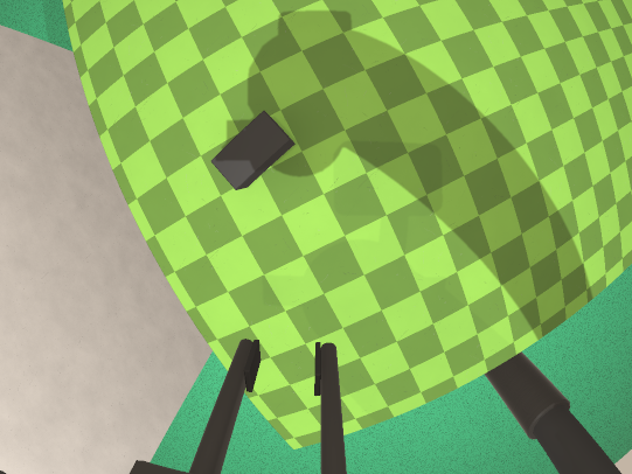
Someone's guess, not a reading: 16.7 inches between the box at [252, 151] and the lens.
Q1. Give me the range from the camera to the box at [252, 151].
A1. The depth is 9.6 inches.

